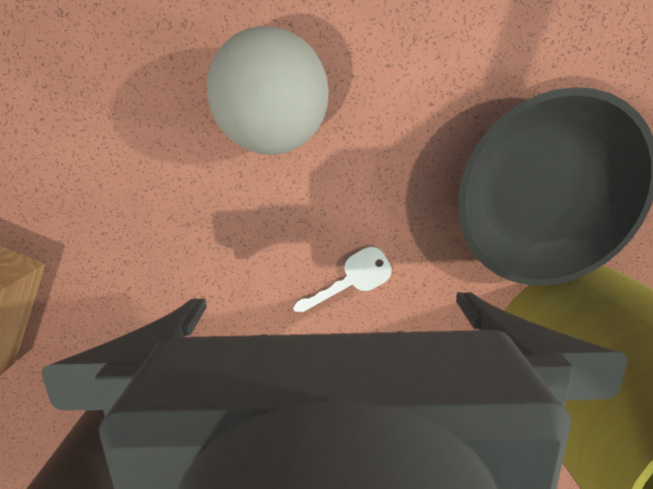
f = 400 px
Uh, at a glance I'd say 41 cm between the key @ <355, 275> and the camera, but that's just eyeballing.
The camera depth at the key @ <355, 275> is 19 cm.
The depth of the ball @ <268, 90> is 12 cm.
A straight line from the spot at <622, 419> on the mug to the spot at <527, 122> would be 11 cm long.
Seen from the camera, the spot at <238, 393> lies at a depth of 8 cm.
